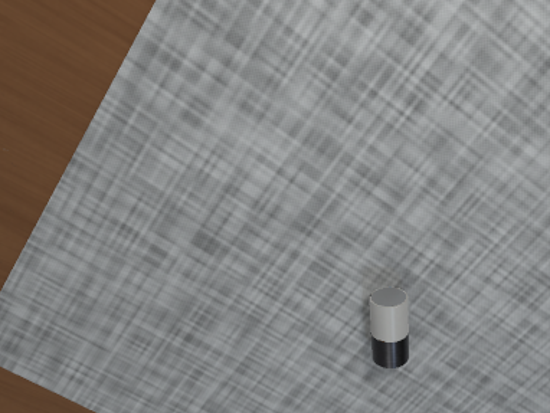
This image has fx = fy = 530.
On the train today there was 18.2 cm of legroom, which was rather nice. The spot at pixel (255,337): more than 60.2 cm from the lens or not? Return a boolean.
false
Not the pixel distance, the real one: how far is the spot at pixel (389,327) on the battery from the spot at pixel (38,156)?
approx. 24.6 cm
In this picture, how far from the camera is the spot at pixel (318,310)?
approx. 37.4 cm
